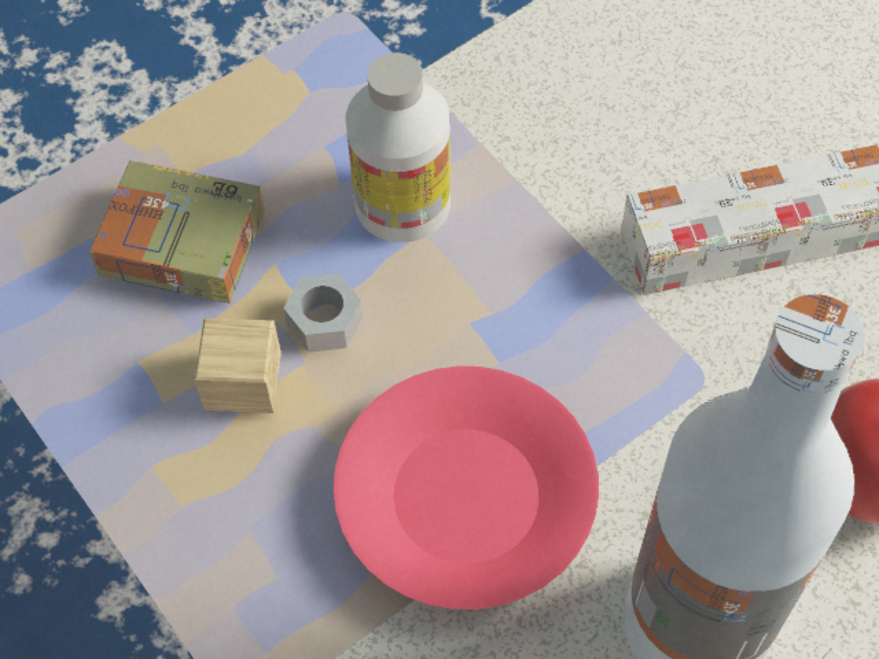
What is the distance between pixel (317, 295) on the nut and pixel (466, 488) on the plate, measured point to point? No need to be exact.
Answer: 0.15 m
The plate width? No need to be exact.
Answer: 0.14 m
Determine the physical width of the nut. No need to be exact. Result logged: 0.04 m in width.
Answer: 0.04 m
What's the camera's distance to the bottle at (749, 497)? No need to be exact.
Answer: 0.52 m
